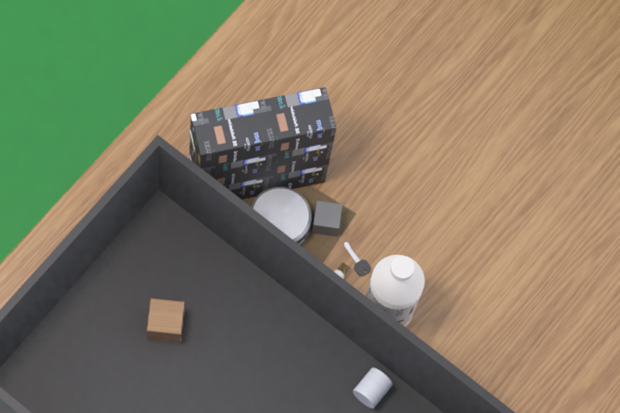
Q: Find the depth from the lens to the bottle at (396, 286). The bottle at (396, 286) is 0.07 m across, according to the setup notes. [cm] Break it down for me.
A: Real size ≈ 7.0 cm (given)
Edges: (371, 278), (419, 297)
Size in the image = √((419 - 371)² + (297 - 278)²) = 52 px
Focal length ≈ 2100 px
Depth = focal length × real size / size in the image = 2100 × 7.0 / 52 = 282.7 cm
